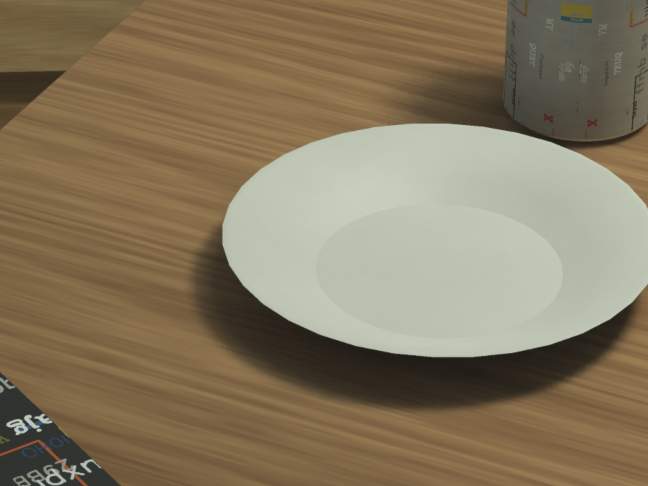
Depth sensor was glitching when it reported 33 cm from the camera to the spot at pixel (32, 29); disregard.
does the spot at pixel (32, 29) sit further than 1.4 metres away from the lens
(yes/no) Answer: Yes
